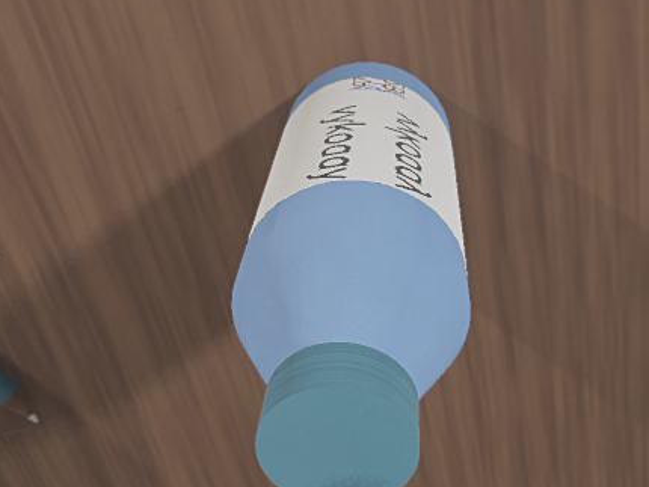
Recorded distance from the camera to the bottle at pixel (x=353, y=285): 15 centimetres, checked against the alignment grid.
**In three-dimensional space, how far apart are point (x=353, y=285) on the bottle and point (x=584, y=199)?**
around 12.9 centimetres

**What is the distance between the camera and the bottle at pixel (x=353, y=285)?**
15 centimetres

